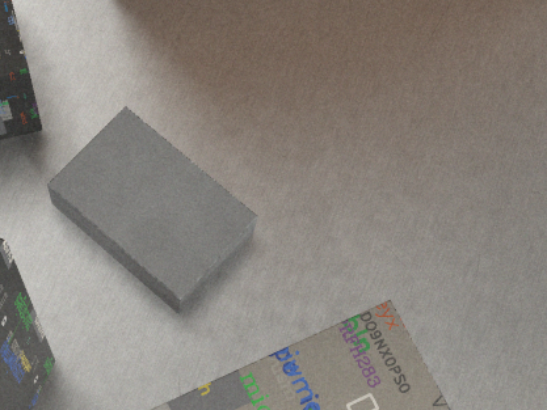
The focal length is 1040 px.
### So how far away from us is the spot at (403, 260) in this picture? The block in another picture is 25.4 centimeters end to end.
I'd estimate 62.9 centimeters.

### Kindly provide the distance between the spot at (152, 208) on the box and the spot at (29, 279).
That's roughly 8.6 centimeters.

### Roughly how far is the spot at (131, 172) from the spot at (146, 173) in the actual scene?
Around 0.8 centimeters, point to point.

